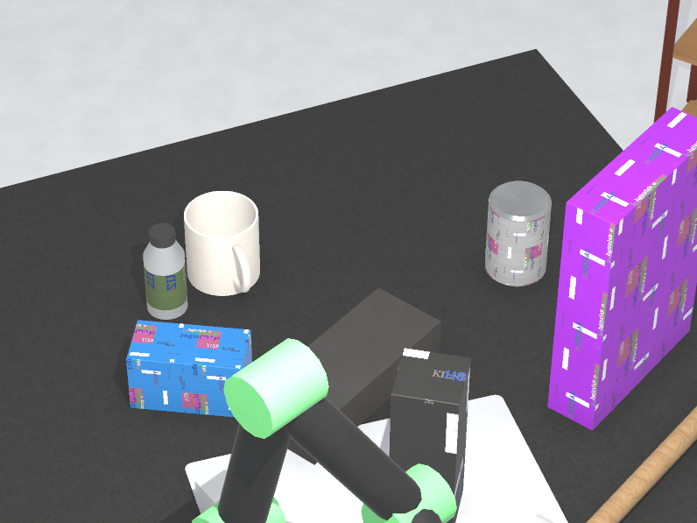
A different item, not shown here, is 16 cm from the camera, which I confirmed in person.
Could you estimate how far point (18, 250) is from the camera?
264 cm

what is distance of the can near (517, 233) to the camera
253 cm

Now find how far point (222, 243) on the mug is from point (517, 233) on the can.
35 cm

